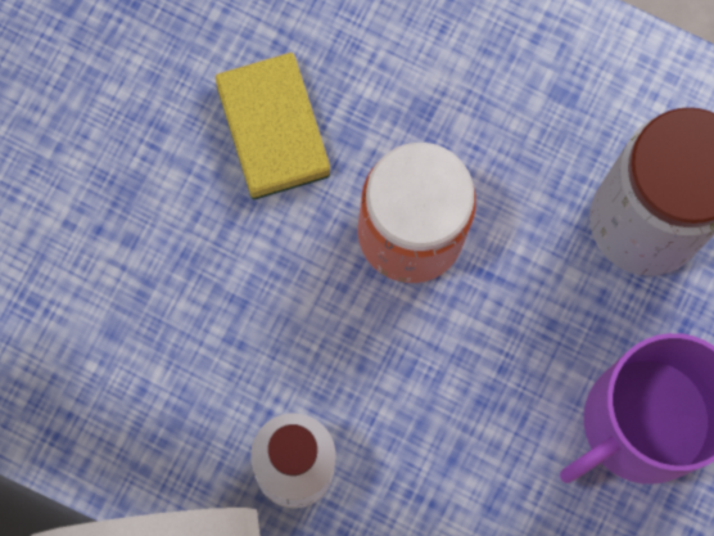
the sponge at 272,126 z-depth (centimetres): 117.1
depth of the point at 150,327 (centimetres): 116.5
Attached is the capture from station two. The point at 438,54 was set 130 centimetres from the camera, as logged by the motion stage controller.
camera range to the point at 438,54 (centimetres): 130
